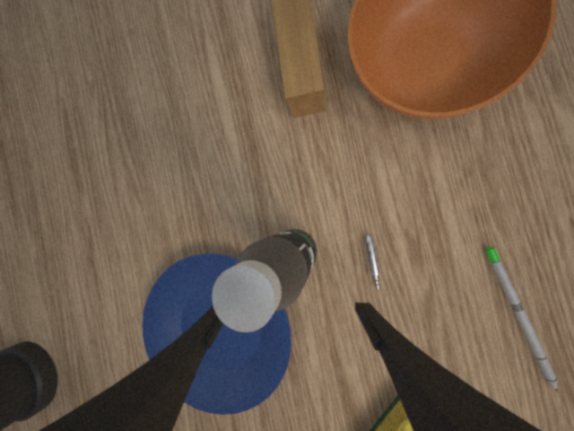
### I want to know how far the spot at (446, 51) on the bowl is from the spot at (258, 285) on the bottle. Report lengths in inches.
10.2 inches.

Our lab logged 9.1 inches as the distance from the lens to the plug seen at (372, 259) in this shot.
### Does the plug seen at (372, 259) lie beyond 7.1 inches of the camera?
Yes.

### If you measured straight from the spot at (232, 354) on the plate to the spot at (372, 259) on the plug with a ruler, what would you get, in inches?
6.9 inches.

